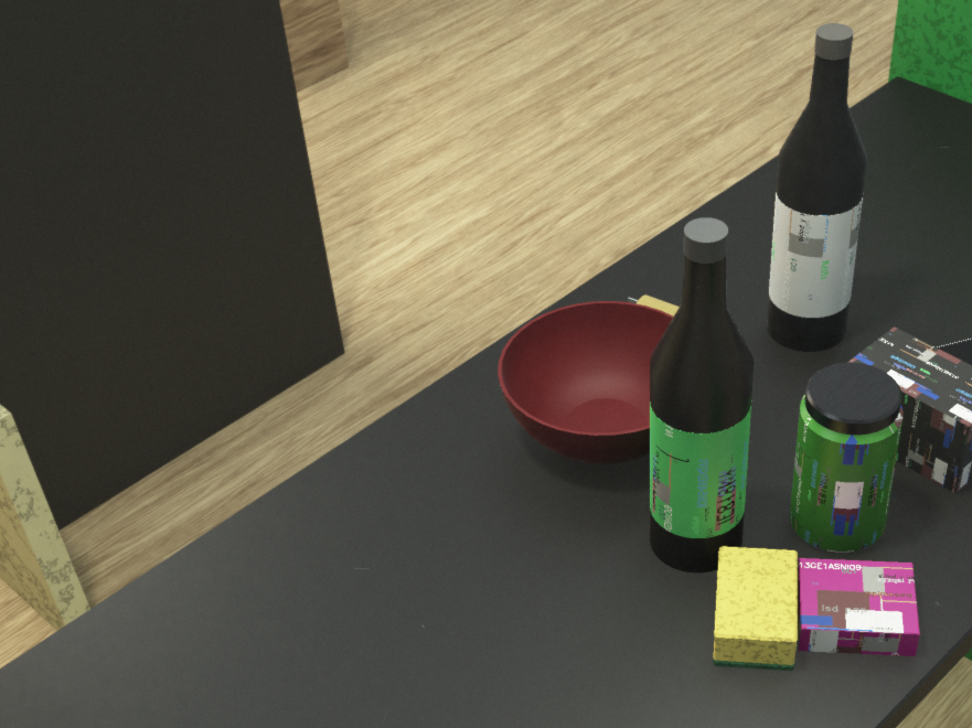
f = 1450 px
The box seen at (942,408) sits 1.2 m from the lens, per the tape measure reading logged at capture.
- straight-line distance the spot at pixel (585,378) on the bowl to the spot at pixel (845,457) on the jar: 0.316 m
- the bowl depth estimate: 1.348 m
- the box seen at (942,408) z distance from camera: 1.2 m
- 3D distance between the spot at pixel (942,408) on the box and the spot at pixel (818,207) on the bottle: 0.215 m
